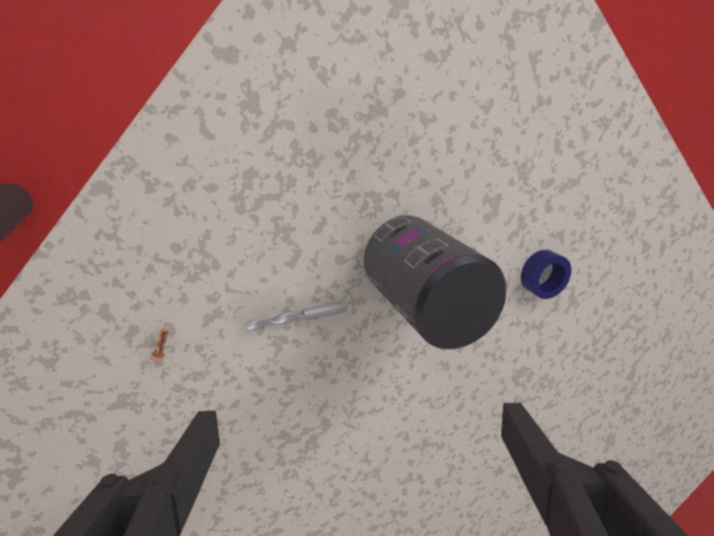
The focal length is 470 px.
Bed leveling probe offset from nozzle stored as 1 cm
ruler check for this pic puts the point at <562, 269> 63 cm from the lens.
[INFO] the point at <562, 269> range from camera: 63 cm
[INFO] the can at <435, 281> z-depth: 41.1 cm
